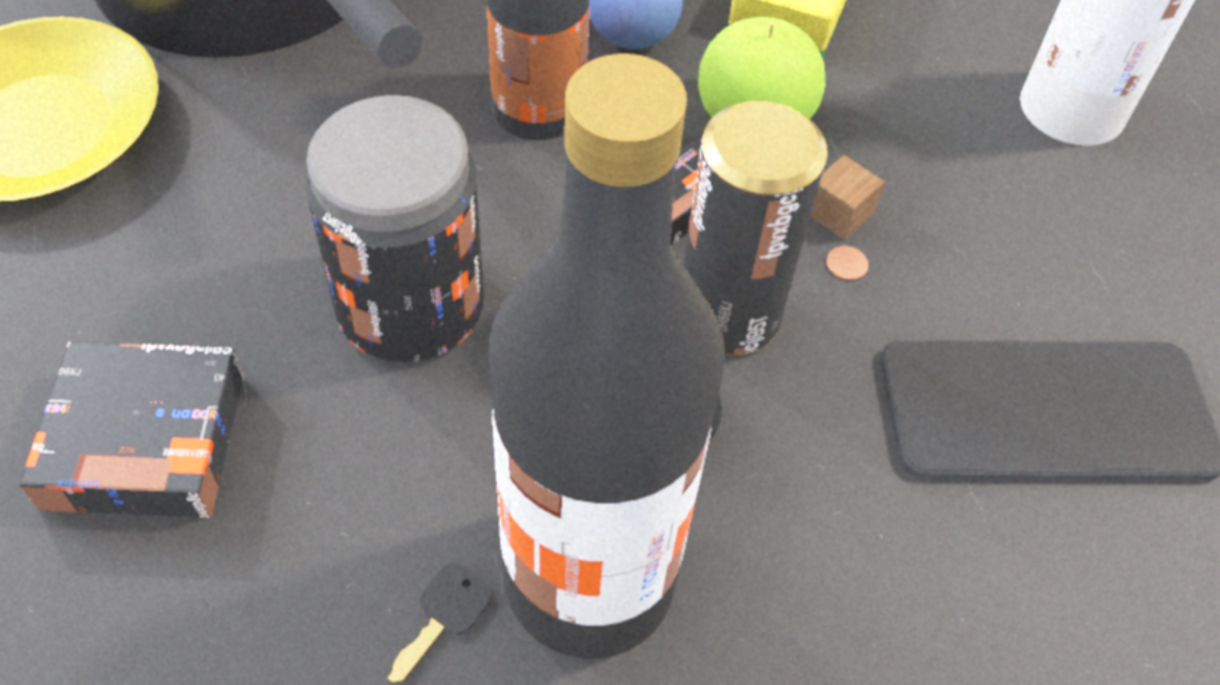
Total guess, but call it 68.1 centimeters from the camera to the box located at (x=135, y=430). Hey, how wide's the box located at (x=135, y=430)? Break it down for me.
Distance ~ 55.6 cm
Edge pixels: (39, 425), (229, 433)
Size in pixels = sqrt((229 - 39)**2 + (433 - 425)**2) = 190 px
Focal length ~ 1220 px
Real size = distance * size in pixels / focal length = 55.6 * 190 / 1220 = 8.7 cm
